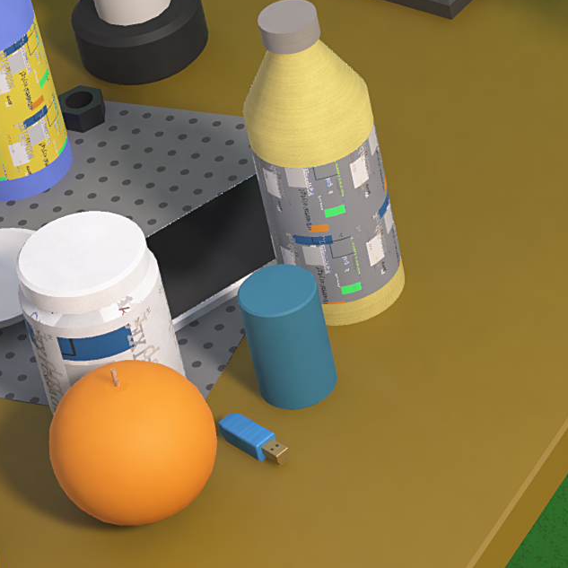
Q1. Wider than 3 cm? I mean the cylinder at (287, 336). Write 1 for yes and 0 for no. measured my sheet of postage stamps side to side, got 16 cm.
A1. 1

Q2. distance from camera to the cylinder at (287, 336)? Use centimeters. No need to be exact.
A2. Around 170 cm

